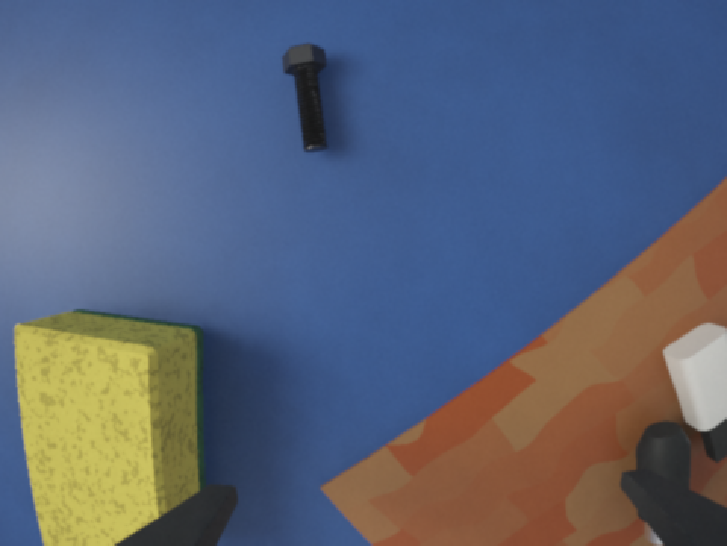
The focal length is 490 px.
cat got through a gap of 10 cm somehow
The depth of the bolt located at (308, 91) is 15 cm.
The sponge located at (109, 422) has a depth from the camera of 13 cm.
